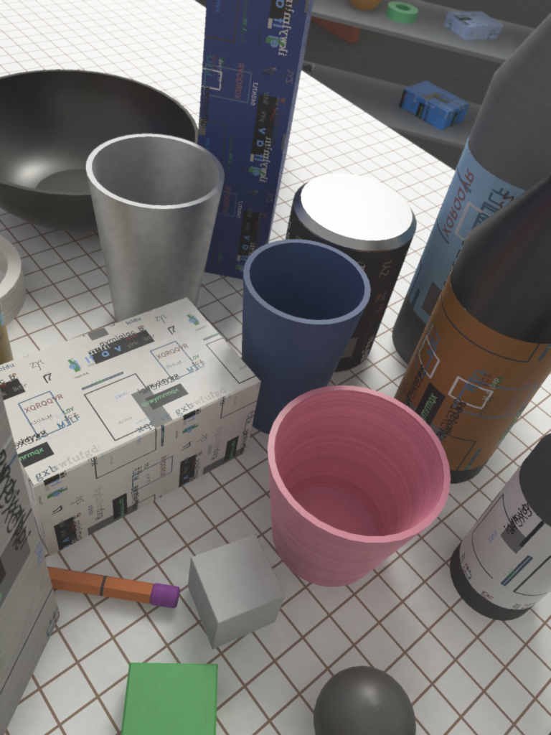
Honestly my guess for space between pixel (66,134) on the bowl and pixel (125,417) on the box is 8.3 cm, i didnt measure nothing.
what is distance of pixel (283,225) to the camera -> approximately 53.4 cm
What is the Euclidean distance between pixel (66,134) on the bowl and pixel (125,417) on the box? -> approximately 34.5 cm
